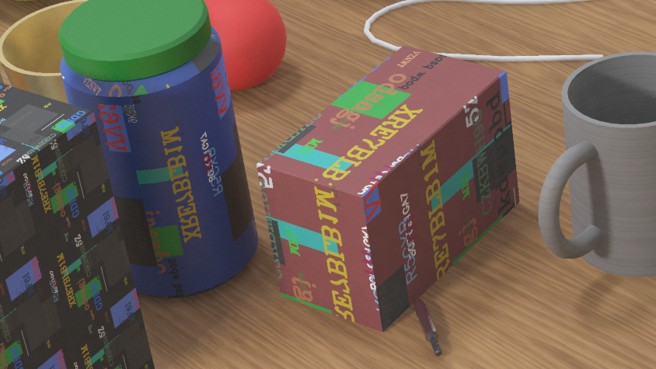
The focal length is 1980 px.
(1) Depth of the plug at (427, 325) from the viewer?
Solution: 0.958 m
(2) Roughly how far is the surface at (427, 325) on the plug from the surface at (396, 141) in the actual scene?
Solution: 0.09 m
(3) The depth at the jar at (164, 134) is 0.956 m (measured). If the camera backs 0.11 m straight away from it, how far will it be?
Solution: 1.066 m
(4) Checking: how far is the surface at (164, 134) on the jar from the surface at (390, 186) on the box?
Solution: 0.112 m
